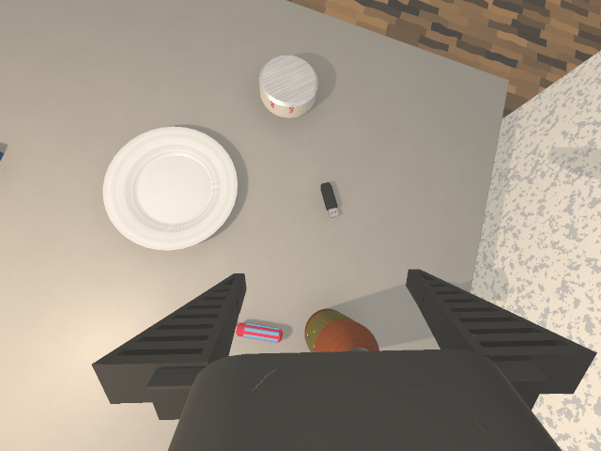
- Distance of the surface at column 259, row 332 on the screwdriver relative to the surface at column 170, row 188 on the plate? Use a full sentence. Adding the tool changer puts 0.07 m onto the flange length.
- The 3D distance between the surface at column 170, row 188 on the plate and the surface at column 259, row 332 on the screwdriver comes to 0.23 m.
